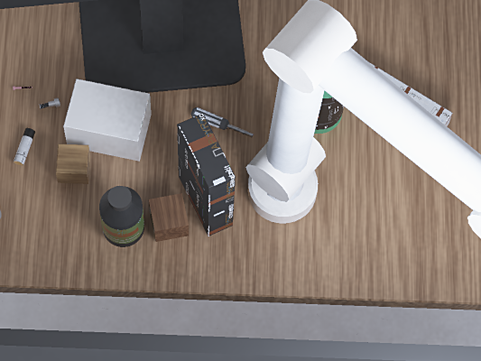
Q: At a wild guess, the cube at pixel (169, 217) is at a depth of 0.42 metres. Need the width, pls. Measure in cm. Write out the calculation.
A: Distance ≈ 235.6 cm
Edges: (152, 220), (186, 214)
Size in the image = sqrt((186 - 152)^2 + (220 - 214)^2) = 35 px
Focal length ≈ 1810 px
True size = distance * size in the image / focal length = 235.6 * 35 / 1810 = 4.6 cm
